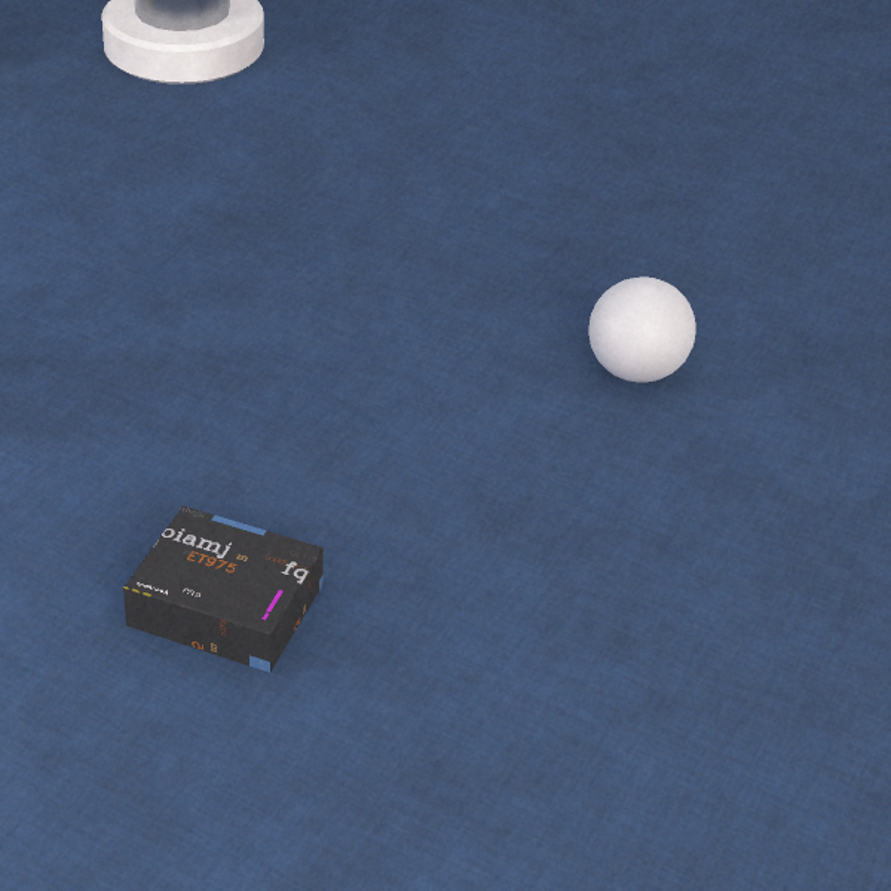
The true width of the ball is 0.065 metres.
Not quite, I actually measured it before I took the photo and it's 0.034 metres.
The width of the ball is 0.034 metres.
